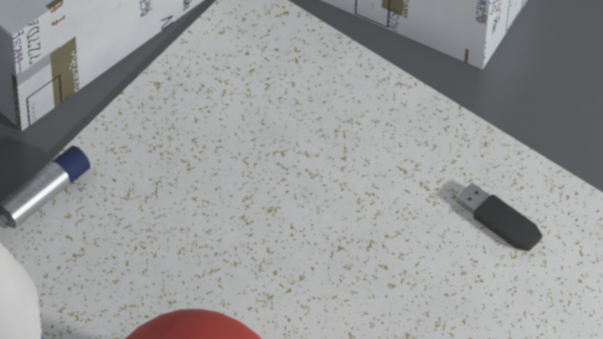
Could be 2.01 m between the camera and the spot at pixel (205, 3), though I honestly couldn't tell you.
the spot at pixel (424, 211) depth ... 1.42 m
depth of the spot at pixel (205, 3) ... 1.5 m
